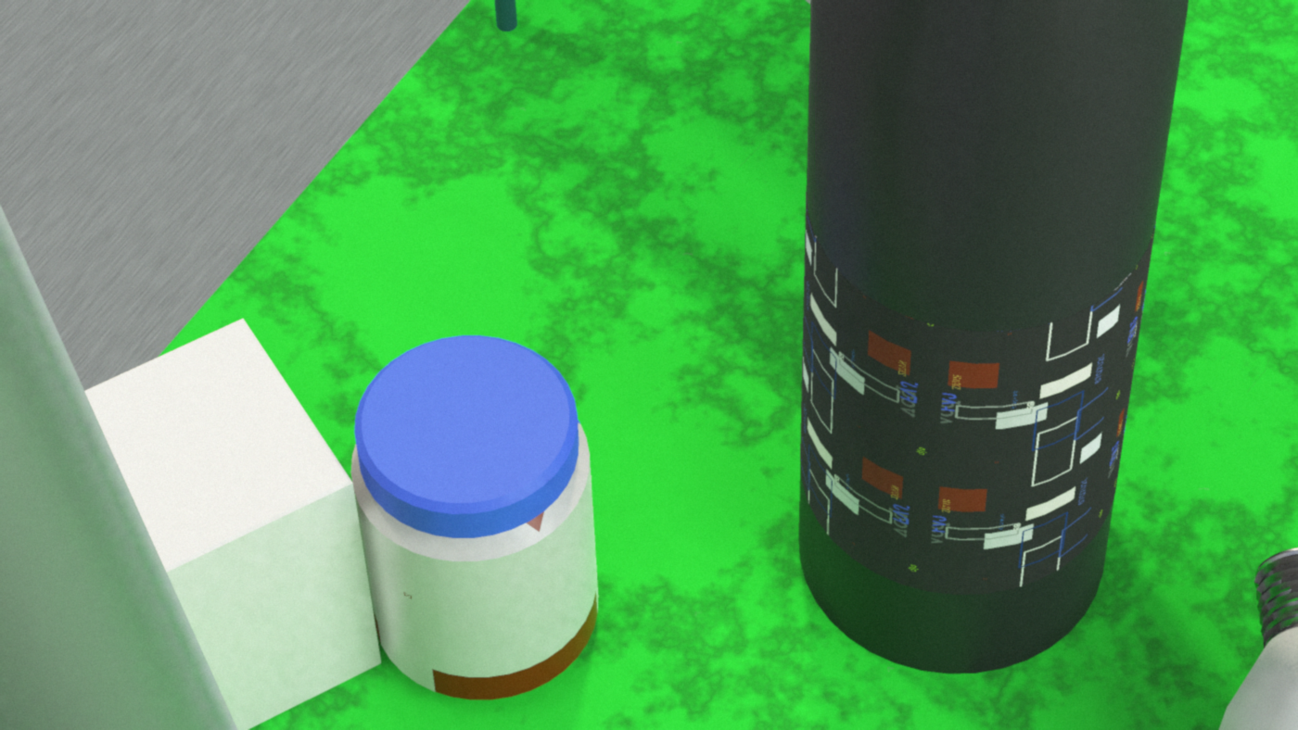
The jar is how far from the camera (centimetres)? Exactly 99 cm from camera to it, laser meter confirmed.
99 cm
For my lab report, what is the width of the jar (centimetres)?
7 cm
